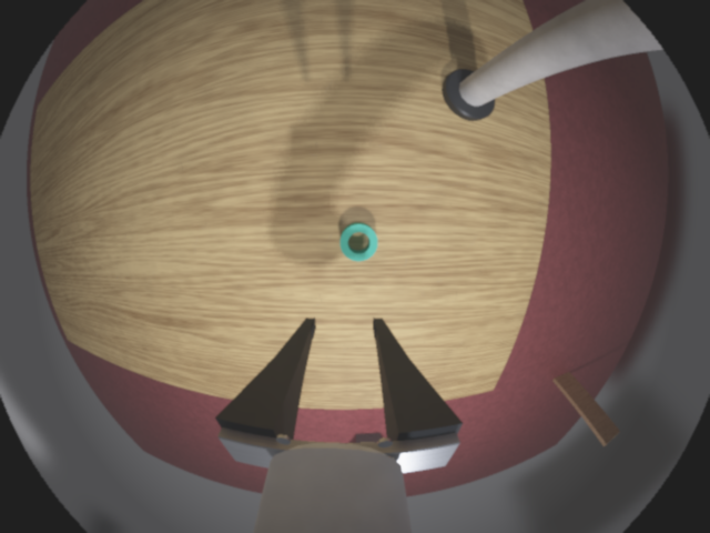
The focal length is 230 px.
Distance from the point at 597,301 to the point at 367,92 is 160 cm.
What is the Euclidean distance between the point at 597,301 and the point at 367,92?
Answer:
160 cm
